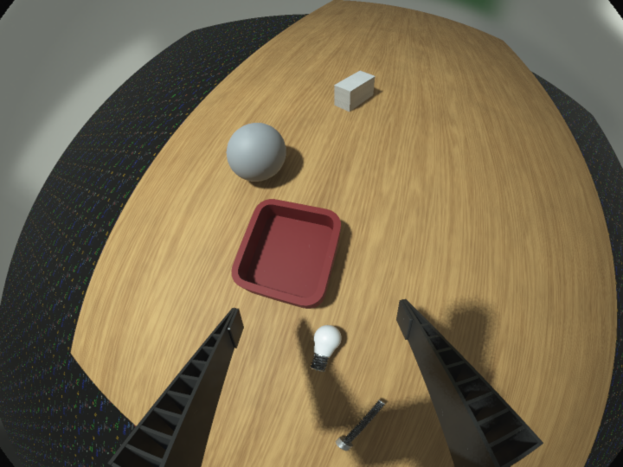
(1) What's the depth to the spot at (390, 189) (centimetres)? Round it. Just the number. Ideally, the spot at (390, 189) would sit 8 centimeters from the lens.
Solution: 25
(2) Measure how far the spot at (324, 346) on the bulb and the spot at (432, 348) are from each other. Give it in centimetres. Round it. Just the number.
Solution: 10
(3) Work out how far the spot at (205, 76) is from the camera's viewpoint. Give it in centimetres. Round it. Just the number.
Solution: 206
